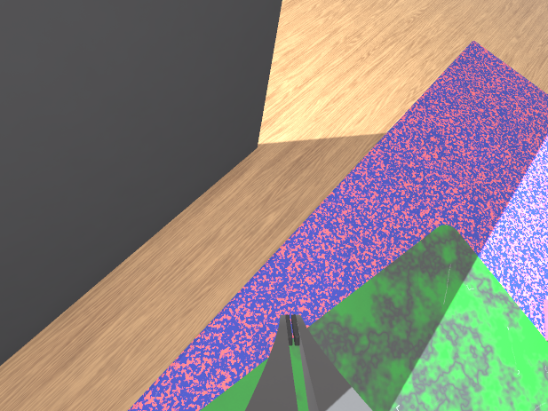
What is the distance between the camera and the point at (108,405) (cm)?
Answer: 65.2
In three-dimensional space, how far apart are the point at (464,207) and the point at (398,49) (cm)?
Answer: 131.6
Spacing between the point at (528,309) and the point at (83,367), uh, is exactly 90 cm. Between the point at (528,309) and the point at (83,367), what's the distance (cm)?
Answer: 90
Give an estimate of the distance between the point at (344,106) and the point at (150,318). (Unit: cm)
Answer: 102.7
